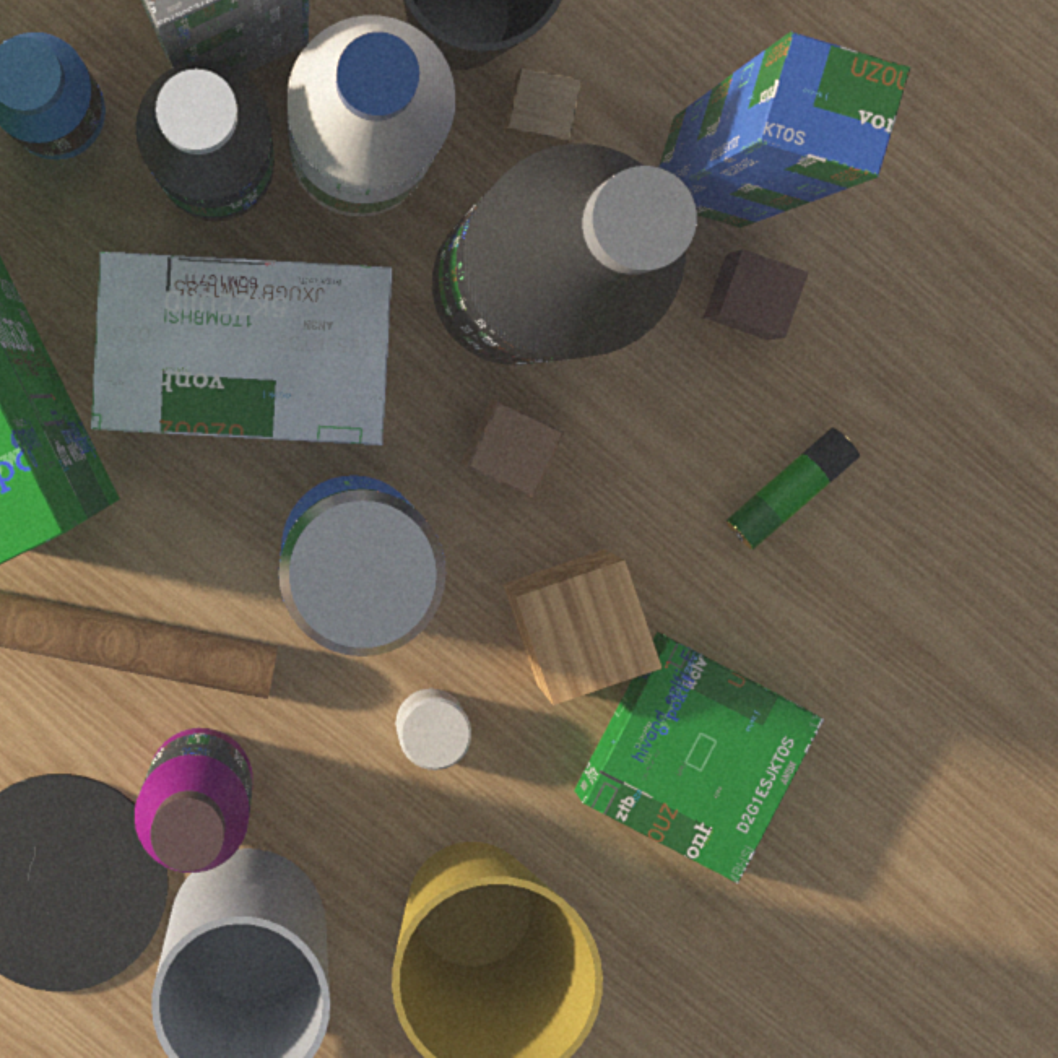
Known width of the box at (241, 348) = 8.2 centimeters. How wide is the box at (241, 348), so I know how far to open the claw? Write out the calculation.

Physical size = 8.2 cm (from the question)
There's nothing to calculate: the width is 8.2 cm.
